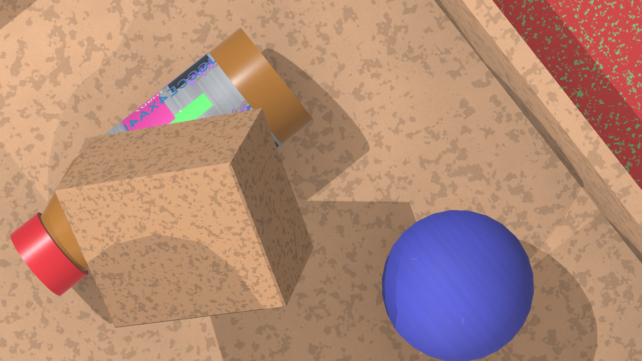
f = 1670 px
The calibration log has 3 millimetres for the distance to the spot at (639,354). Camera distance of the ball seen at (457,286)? Approx. 599 millimetres.
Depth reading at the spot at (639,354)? Roughly 656 millimetres. The 3 millimetres figure must have the wrong number or unit.
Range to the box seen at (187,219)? Approx. 560 millimetres.
